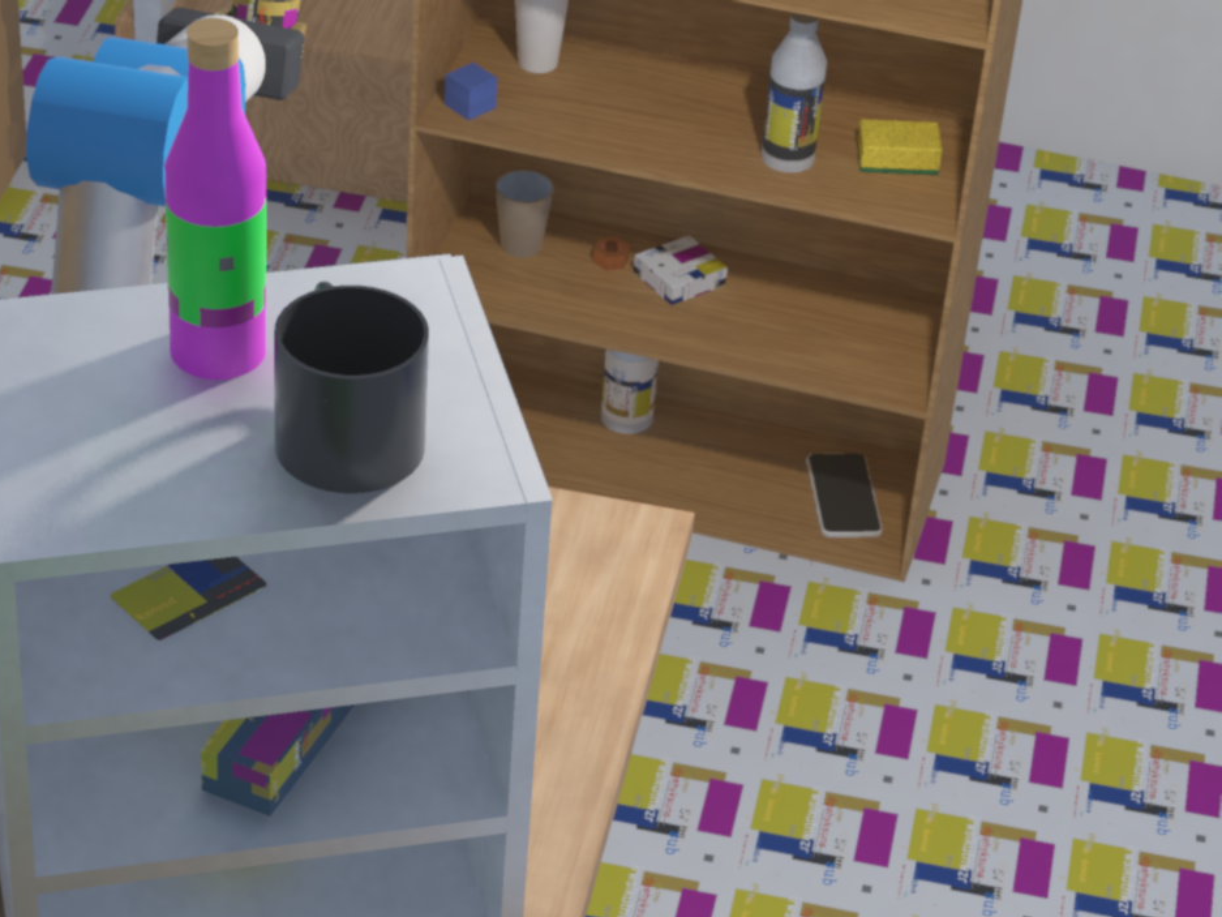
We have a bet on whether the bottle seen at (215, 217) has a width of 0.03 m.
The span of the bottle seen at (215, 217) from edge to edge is 0.06 m.
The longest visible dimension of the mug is 0.13 m.
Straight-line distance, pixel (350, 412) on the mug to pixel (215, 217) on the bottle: 0.15 m.
